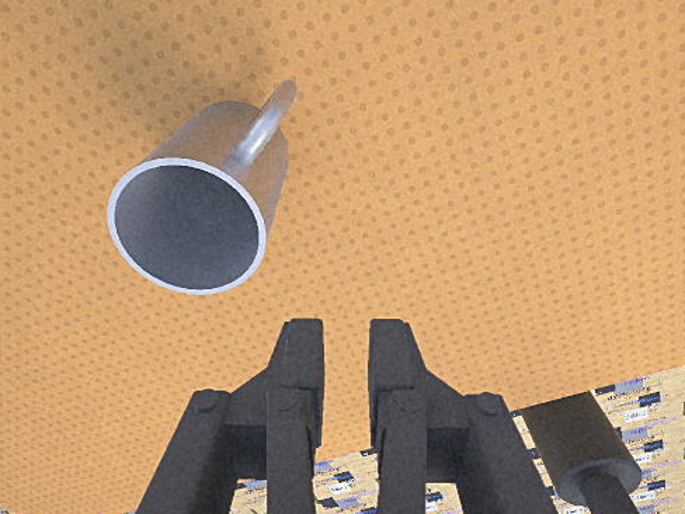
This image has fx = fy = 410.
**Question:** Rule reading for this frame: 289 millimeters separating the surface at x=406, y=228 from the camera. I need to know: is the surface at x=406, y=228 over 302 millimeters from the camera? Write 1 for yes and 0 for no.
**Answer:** 0

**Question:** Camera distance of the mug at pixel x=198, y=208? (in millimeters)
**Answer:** The camera is 243 millimeters from the mug at pixel x=198, y=208.

